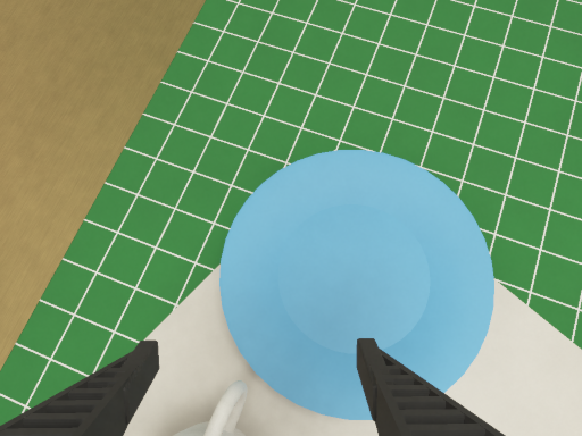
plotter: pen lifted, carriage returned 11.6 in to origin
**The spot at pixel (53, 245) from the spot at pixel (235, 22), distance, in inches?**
~41.7 in.

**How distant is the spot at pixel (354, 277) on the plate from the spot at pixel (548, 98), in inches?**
~10.1 in.

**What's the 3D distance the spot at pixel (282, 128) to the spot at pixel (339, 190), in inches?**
~3.4 in.

